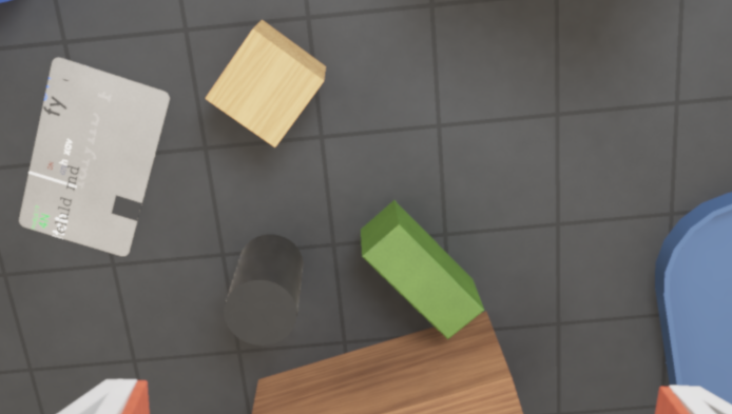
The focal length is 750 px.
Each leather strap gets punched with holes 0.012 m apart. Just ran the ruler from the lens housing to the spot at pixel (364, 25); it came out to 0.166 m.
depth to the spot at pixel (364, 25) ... 0.166 m
